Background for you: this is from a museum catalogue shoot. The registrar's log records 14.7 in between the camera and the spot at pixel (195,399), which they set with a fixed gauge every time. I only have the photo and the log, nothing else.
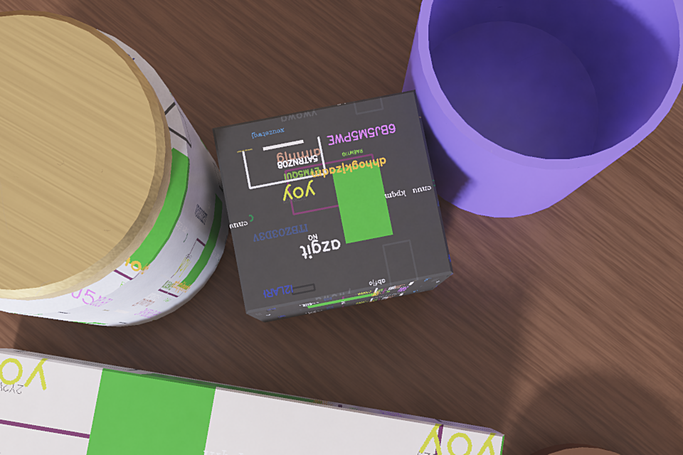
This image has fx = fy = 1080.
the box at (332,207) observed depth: 13.3 in
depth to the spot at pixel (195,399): 14.7 in
